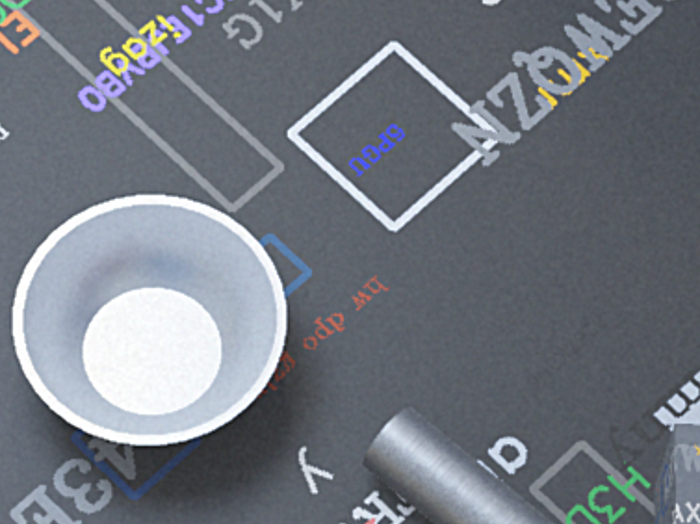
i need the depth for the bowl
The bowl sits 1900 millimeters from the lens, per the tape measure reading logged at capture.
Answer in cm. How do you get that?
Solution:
Distance = 190.0 cm (given)
No estimate is needed, so the answer is 190.0 cm.
